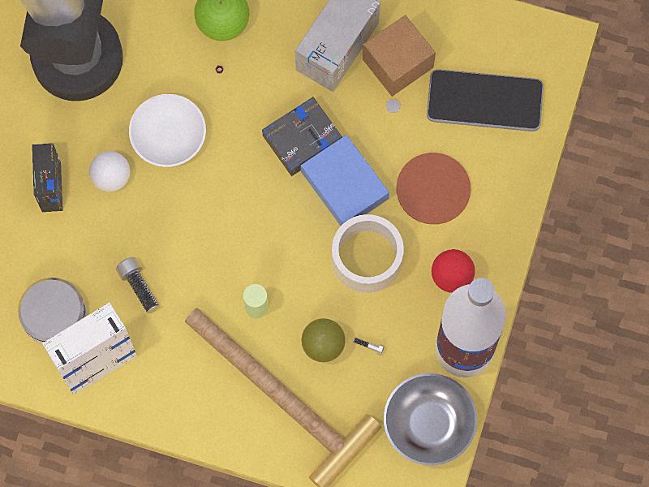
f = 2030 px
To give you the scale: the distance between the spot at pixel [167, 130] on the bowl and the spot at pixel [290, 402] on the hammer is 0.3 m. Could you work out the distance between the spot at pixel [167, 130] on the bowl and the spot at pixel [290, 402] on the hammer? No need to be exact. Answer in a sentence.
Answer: The direct distance between the spot at pixel [167, 130] on the bowl and the spot at pixel [290, 402] on the hammer works out to 0.3 m.
